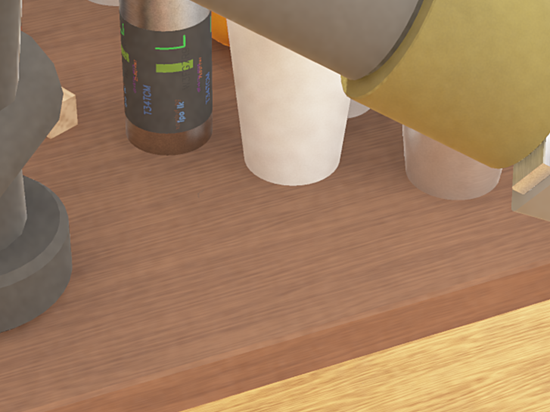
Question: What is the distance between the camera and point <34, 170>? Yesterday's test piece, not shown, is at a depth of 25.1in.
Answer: Approx. 33.6in

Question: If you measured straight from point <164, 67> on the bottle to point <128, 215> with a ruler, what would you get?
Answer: Approx. 3.2in

